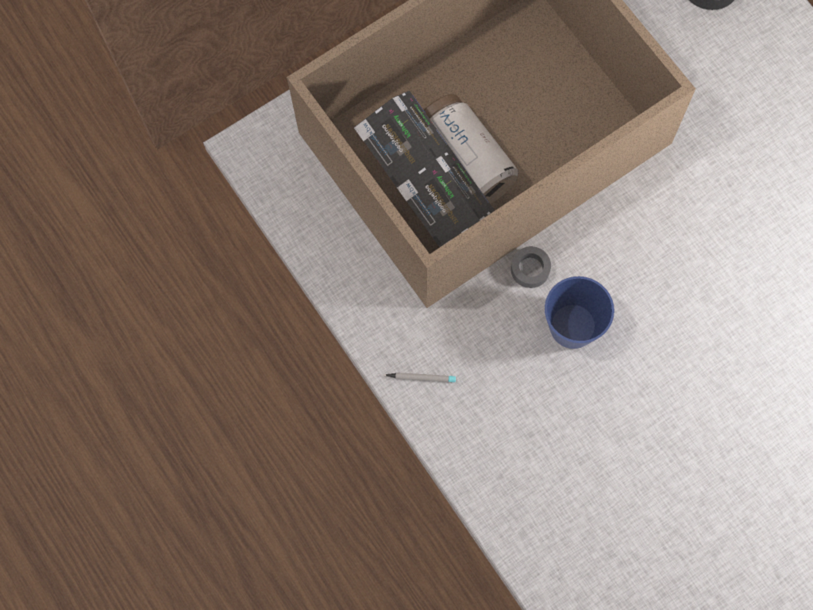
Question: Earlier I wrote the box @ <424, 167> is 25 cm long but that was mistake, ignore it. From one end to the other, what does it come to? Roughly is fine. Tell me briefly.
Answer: My estimate is 18 cm.

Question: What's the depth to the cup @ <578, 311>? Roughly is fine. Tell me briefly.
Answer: Roughly 179 cm.

